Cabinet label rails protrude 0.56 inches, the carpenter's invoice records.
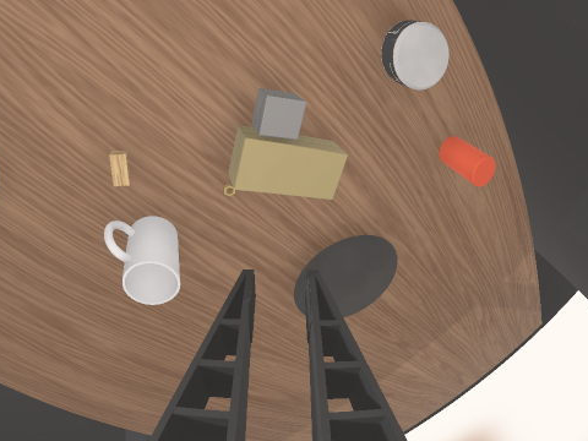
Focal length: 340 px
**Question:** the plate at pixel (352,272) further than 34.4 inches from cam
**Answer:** no

